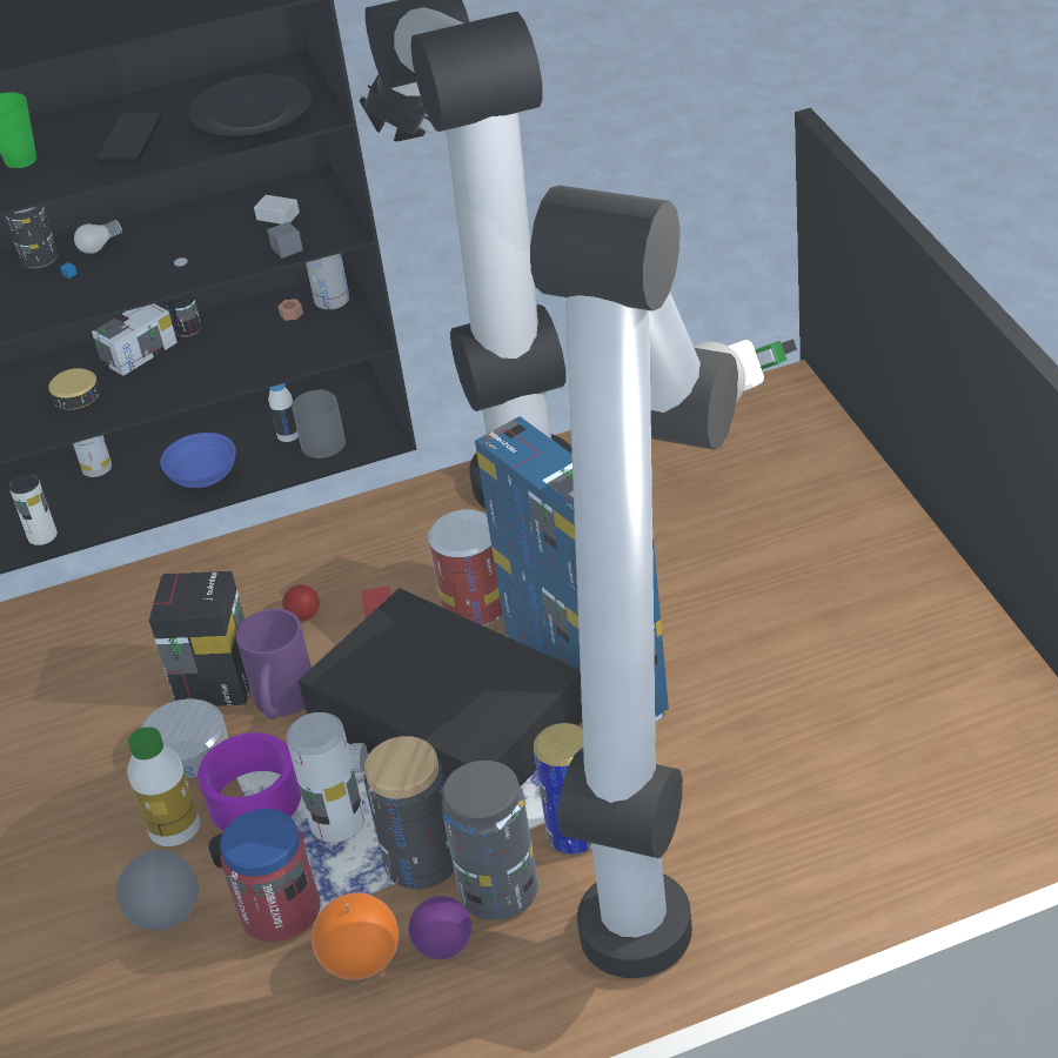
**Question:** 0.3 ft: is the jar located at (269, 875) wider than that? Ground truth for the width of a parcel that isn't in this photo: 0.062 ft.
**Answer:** no

